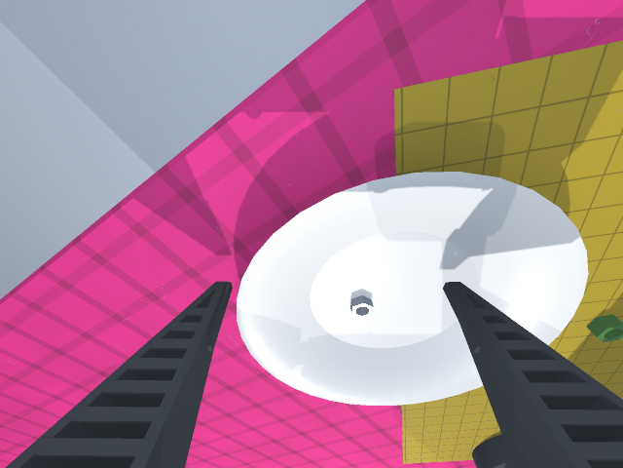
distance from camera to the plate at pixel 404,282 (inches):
5
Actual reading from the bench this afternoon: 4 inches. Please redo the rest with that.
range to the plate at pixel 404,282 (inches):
4
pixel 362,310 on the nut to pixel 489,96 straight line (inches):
3
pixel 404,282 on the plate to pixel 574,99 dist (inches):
3
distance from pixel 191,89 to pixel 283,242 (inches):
32
